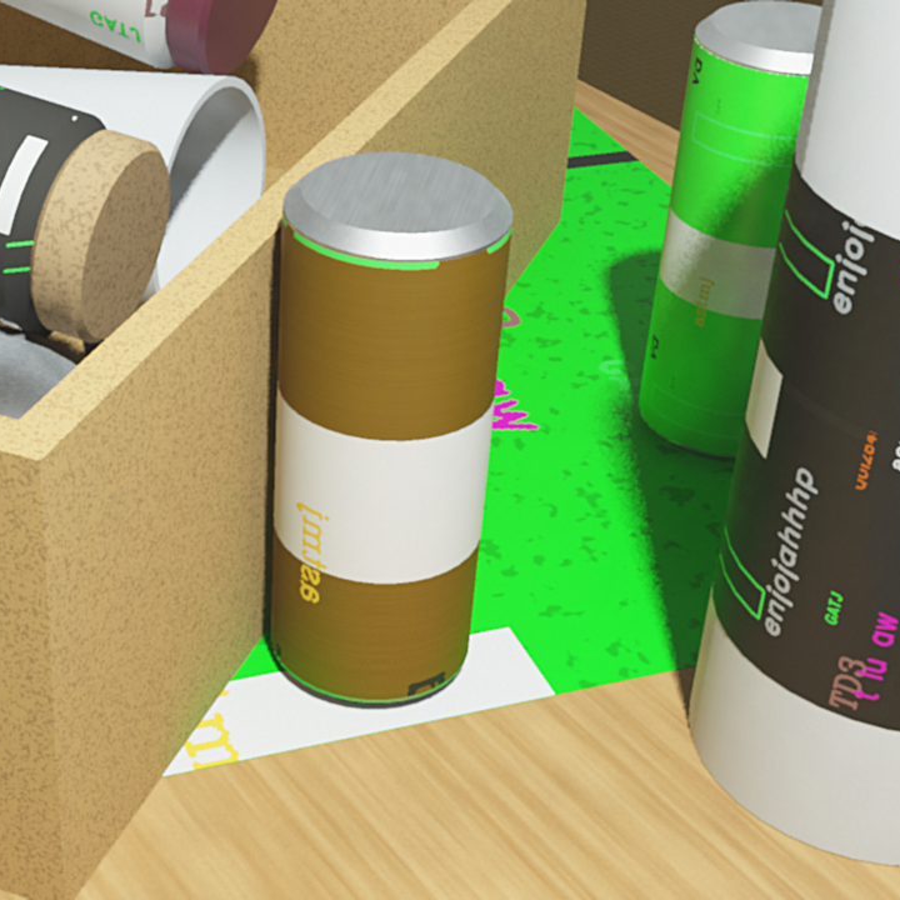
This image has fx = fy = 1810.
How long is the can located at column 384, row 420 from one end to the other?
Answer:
I'd say 139 mm.
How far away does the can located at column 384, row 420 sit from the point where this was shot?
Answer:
It's 415 mm away.
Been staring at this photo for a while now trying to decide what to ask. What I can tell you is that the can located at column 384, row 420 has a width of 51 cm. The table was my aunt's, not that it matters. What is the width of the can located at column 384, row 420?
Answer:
That 51 cm doesn't fit this picture. I'd estimate 51 mm.
